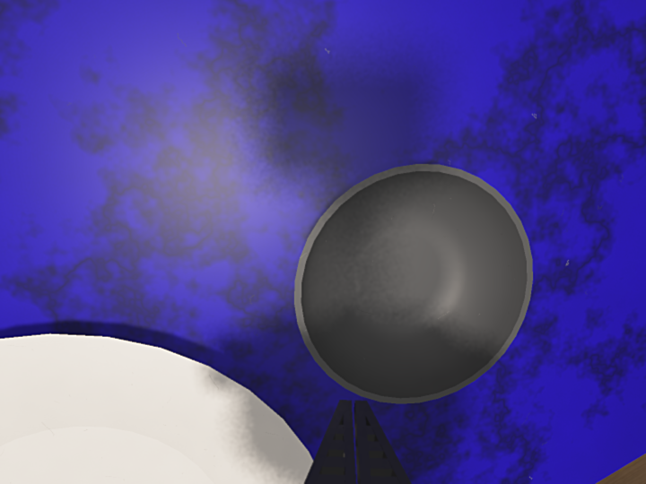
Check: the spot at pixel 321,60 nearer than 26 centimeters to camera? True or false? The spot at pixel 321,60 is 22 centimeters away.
true

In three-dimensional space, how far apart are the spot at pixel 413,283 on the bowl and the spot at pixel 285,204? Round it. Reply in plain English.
It comes to 9 centimeters.

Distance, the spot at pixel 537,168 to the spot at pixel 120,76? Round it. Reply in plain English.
23 centimeters

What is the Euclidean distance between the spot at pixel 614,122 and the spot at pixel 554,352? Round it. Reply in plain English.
15 centimeters

